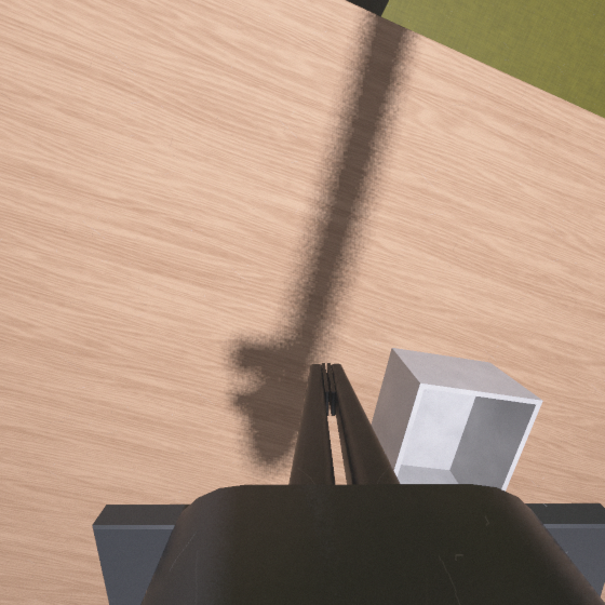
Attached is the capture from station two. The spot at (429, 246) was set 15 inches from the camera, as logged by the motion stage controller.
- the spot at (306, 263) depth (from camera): 14.9 inches
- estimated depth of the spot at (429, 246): 15 inches
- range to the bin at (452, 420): 17.4 inches
